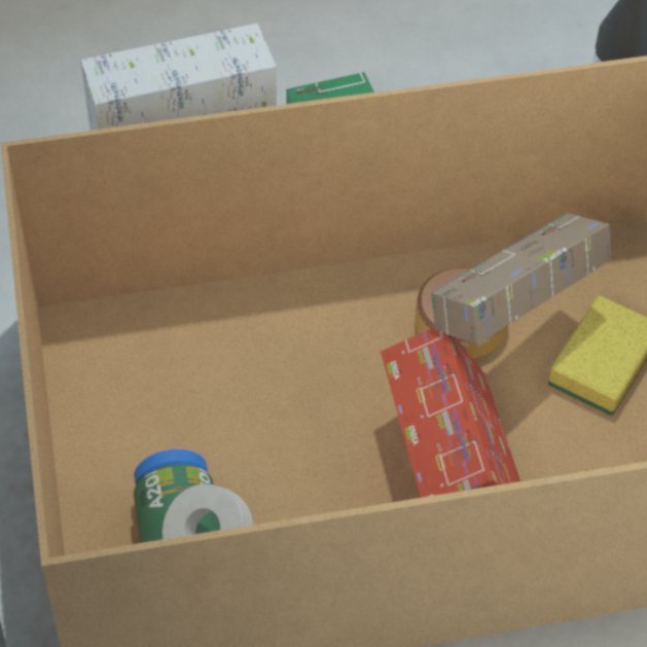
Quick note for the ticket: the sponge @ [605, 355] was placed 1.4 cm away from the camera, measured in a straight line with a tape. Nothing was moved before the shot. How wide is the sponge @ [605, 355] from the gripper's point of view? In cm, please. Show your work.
1.4 cm can't be right, so I'll go by the picture.
Depth ≈ 141.3 cm
Edge pixels: (572, 334), (637, 374)
Size in pixels = √((637 − 572)² + (374 − 334)²) = 76 px
Focal length ≈ 1600 px
Physical size = depth × size in pixels / focal length = 141.3 × 76 / 1600 = 6.7 cm
